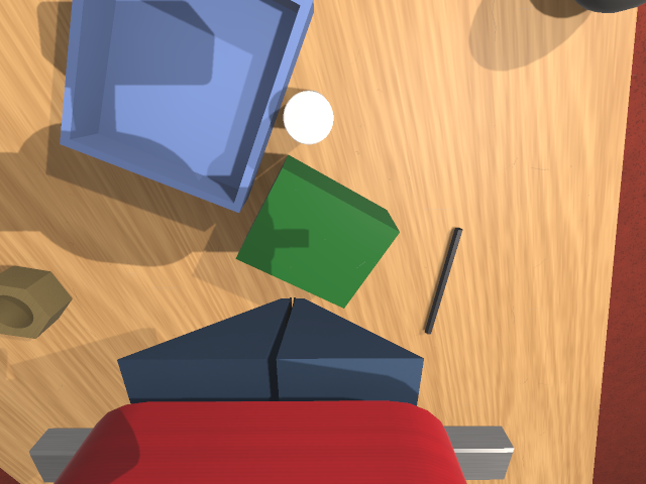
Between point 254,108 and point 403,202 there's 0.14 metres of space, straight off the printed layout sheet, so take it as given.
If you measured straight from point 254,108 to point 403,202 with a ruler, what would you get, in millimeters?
140
